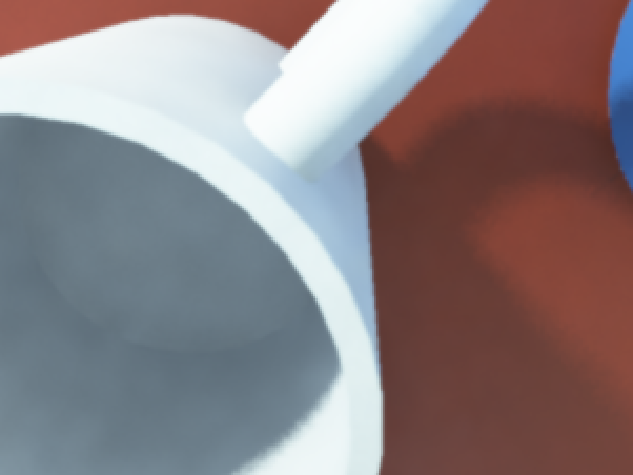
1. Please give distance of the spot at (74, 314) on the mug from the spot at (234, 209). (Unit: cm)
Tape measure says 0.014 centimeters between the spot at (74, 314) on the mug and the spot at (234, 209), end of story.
That 0.014 centimeters doesn't fit this picture. I'd estimate 3.6 centimeters.
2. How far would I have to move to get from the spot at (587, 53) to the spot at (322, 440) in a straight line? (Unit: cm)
Around 8.8 centimeters.
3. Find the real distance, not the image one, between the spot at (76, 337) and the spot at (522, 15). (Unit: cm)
Around 9.7 centimeters.
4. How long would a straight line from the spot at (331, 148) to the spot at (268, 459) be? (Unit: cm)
Around 5.3 centimeters.
